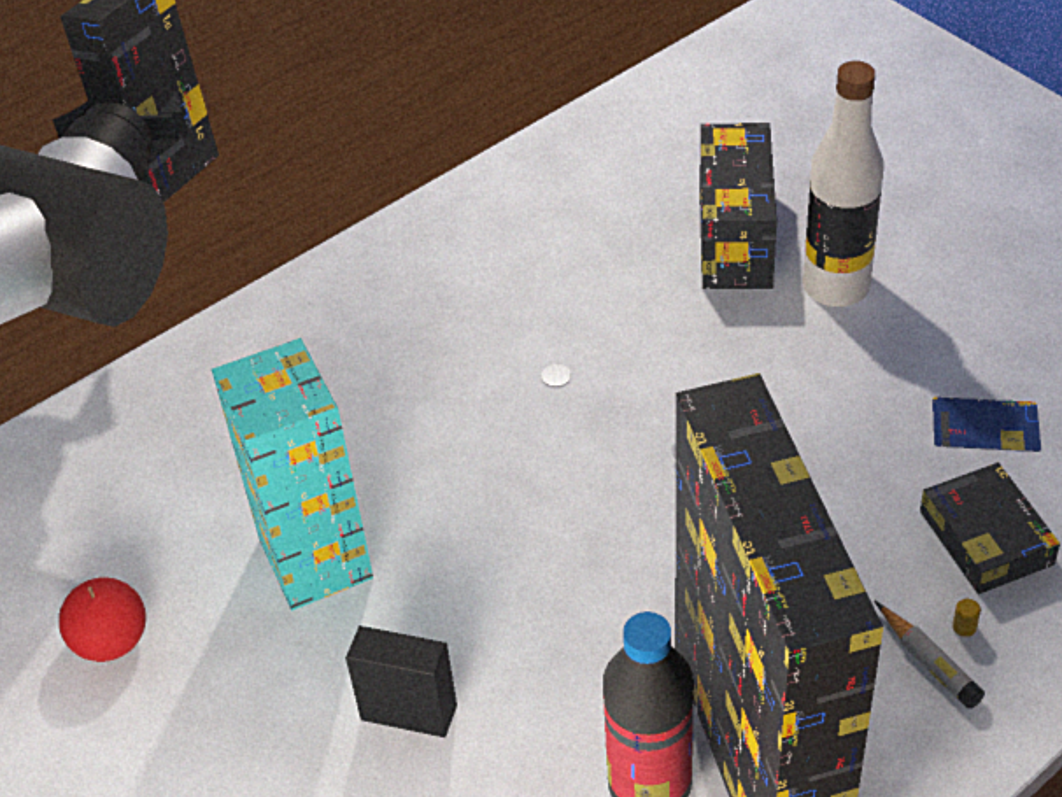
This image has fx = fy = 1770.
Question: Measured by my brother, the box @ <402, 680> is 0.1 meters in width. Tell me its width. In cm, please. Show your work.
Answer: Real size = 10.0 cm, as given
No estimate is needed, so the answer is 10.0 cm.
